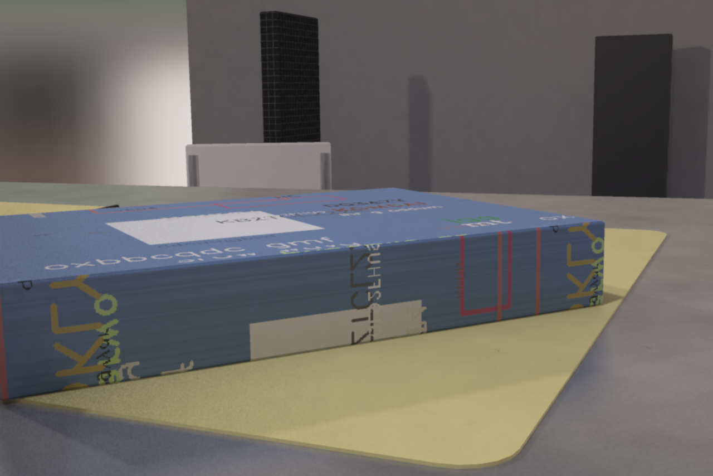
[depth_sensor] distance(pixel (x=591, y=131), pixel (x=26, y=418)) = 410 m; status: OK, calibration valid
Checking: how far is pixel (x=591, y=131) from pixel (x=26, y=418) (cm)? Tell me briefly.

410 m can't be right. It looks like about 406.8 centimeters.

